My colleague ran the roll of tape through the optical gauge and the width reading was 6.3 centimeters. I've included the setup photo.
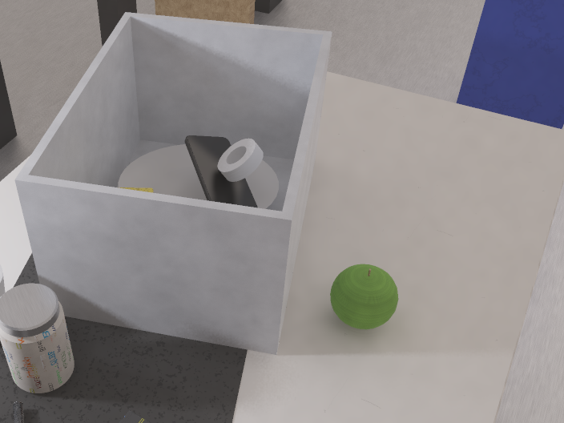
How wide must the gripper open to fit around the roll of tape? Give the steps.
Actual size = 6.3 cm (as stated)
No estimate is needed, so the answer is 6.3 cm.
